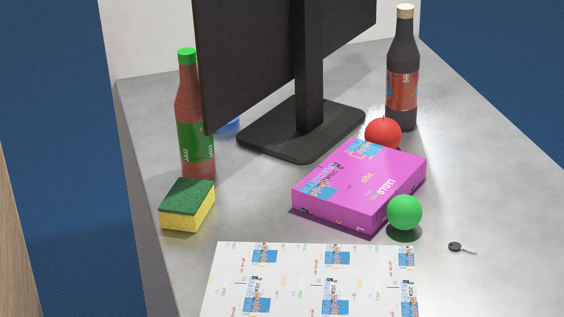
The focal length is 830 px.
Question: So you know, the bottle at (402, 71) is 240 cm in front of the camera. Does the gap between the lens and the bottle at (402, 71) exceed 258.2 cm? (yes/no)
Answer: no

